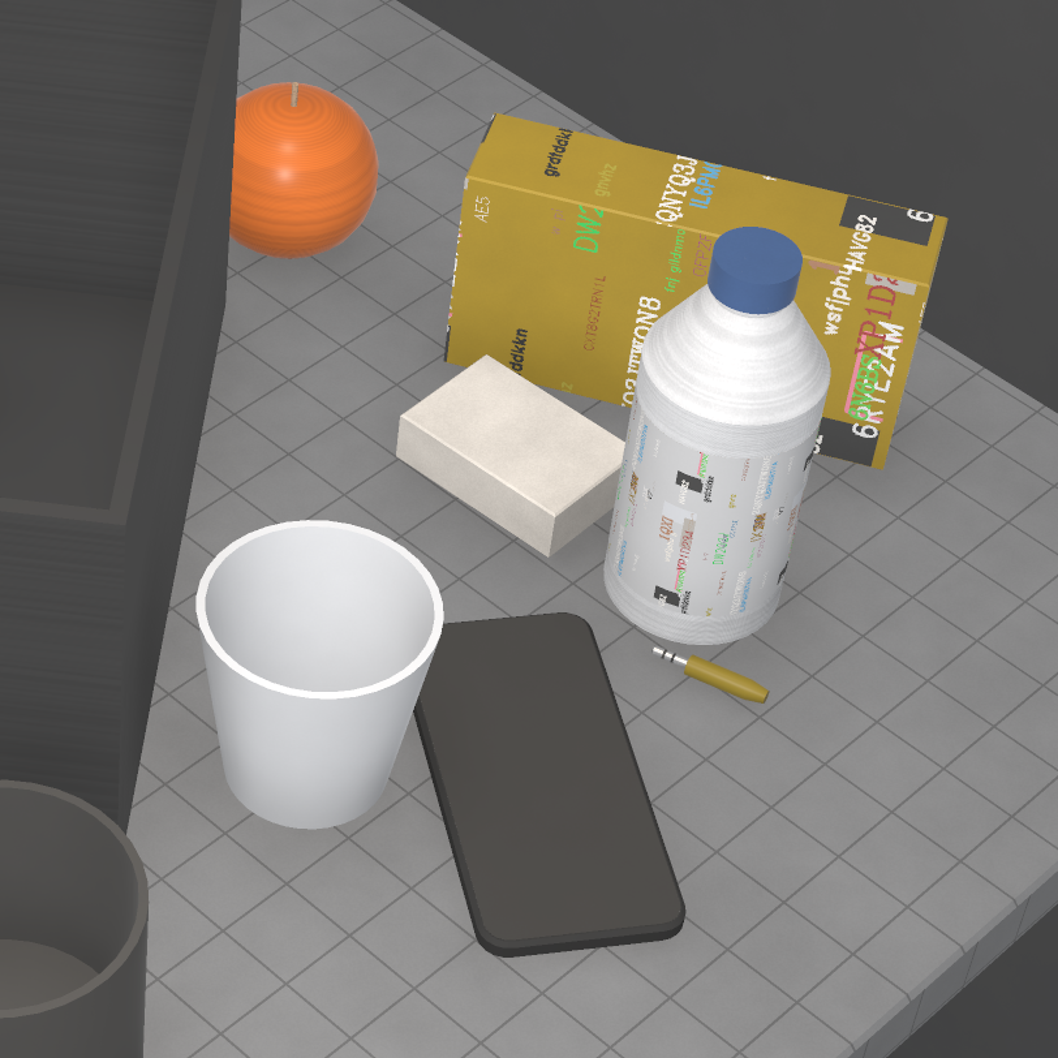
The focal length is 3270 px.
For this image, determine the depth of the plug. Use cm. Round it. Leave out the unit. 116
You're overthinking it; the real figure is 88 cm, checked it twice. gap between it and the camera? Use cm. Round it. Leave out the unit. 88
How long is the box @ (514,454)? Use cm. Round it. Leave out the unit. 6
